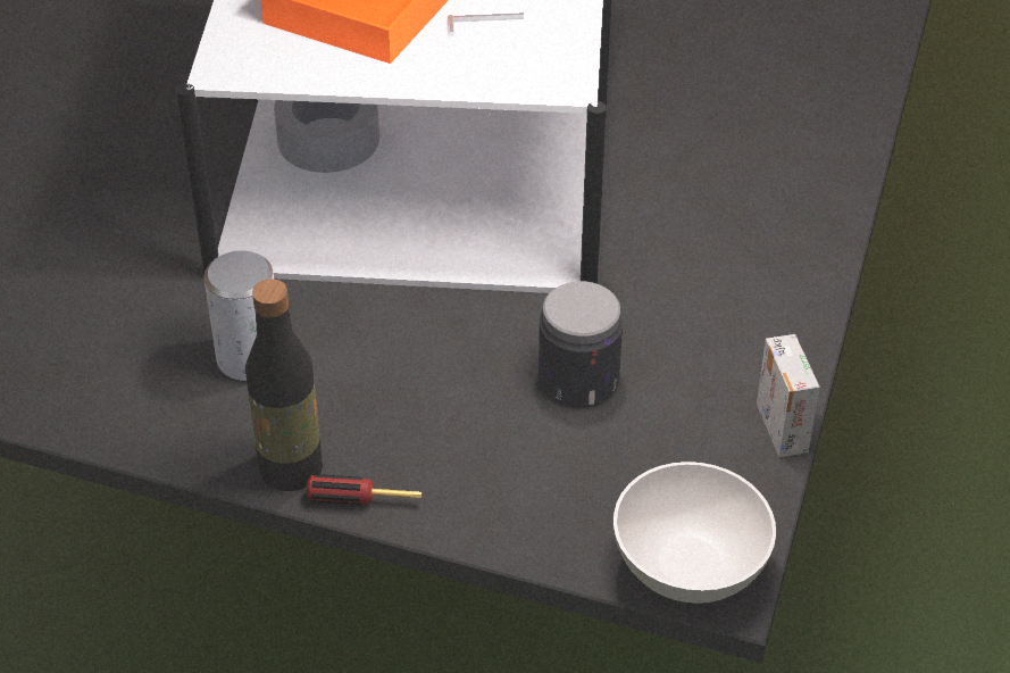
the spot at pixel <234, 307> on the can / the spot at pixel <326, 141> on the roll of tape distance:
0.32 m
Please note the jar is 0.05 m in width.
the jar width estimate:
0.05 m
